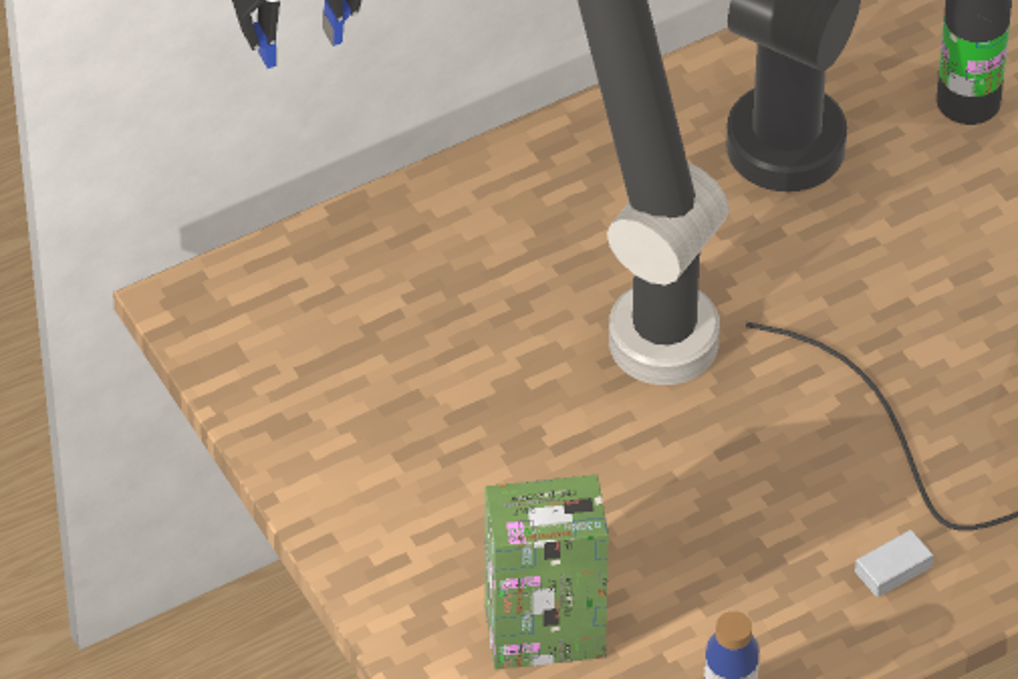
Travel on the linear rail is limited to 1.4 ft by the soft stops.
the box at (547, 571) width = 0.3 ft.
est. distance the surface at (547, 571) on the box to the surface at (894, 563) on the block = 1.1 ft.
